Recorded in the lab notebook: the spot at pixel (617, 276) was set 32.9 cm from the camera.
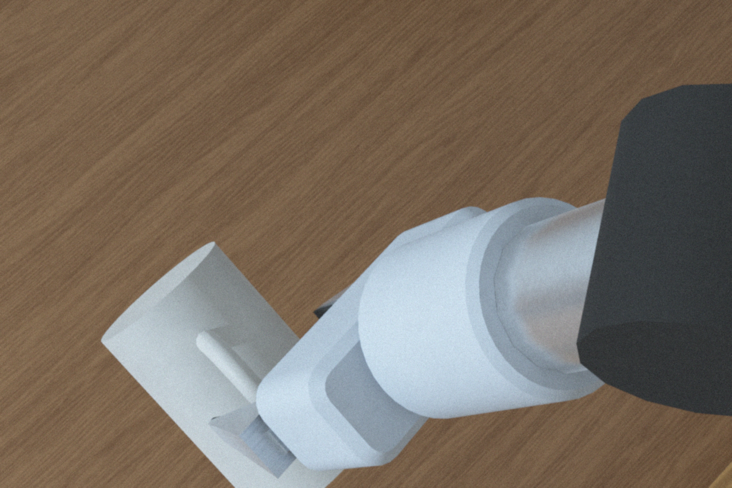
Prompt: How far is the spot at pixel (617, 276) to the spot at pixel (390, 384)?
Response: Straight line: 13.6 cm.

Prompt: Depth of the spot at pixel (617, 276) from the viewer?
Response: It's 32.9 cm away.

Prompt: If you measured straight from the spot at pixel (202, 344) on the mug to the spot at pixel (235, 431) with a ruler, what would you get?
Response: 7.1 cm

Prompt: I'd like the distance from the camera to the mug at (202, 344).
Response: 56.6 cm.

